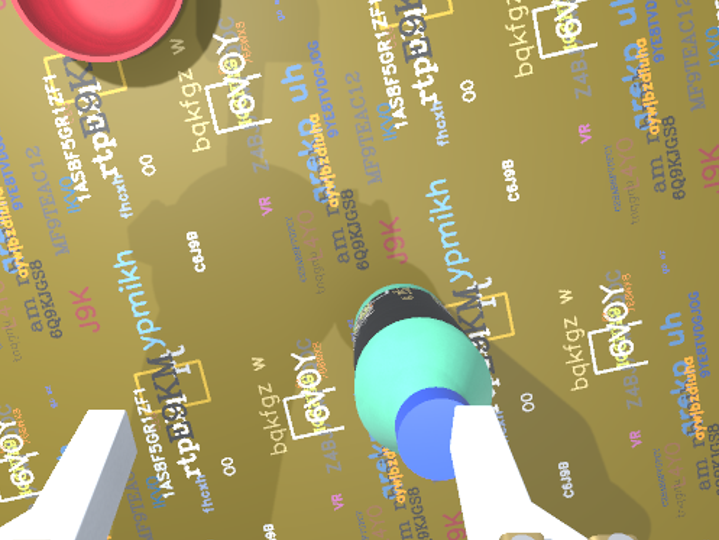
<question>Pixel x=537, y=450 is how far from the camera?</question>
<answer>around 15.6 inches</answer>
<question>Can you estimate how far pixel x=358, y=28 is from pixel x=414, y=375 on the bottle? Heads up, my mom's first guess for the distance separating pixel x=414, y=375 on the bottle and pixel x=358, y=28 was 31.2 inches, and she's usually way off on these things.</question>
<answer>around 8.5 inches</answer>
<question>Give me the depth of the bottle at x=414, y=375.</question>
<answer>around 9.6 inches</answer>
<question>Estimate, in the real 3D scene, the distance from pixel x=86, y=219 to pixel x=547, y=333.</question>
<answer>around 11.3 inches</answer>
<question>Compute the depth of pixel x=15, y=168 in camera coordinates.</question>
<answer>around 14.5 inches</answer>
